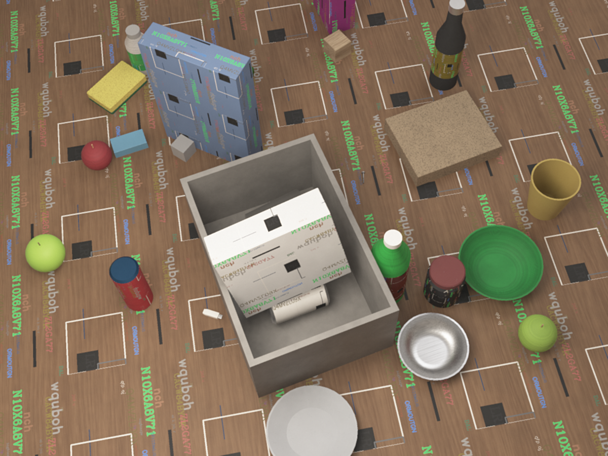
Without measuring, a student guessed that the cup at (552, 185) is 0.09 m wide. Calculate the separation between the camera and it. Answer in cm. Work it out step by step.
Actual size ≈ 11.7 cm
Opposite edges: (529, 210), (569, 163)
Apparent size = √((569 - 529)² + (210 - 163)²) = 62 px
Focal length ≈ 800 px
Distance from the camera = focal length × actual size / apparent size = 800 × 11.7 / 62 = 151.0 cm
